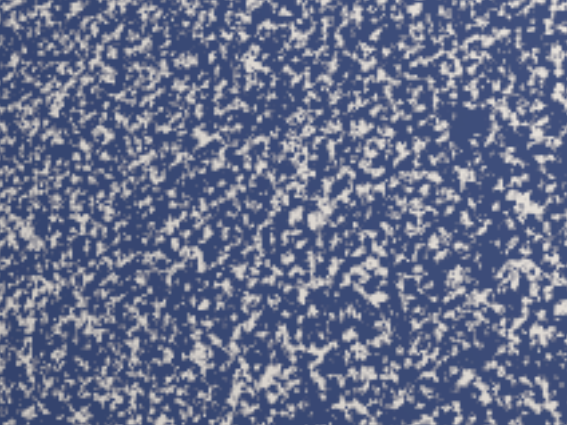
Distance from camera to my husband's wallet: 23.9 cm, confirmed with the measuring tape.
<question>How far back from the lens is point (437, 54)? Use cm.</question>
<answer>33.7 cm</answer>
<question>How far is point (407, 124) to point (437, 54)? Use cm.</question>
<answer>3.2 cm</answer>
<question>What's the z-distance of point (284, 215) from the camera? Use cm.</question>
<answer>35.6 cm</answer>
